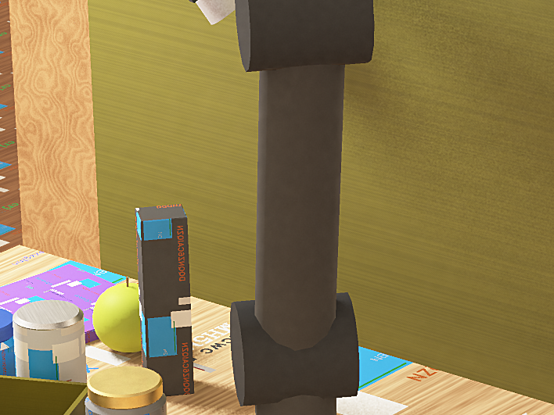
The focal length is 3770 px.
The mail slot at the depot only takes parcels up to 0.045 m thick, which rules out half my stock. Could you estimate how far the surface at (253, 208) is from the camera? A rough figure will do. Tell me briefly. Roughly 3.9 m from the viewpoint.
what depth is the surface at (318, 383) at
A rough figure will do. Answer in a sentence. Its depth is about 3.3 m.
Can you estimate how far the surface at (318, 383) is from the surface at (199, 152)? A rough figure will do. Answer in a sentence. That's roughly 0.7 m.
